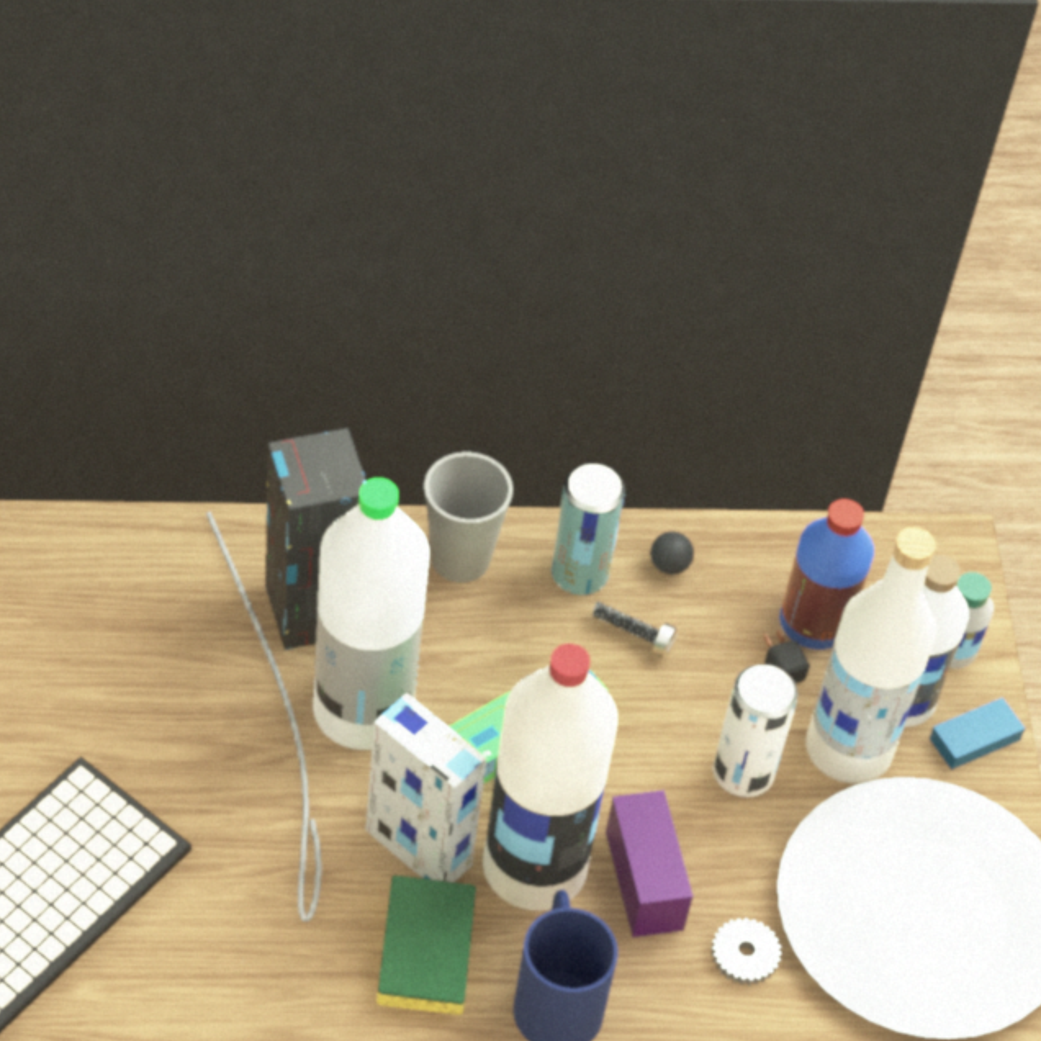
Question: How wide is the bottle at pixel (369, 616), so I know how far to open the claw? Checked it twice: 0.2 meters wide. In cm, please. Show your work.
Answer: Physical span ≈ 20.0 cm, as given
So the width is 20.0 cm.
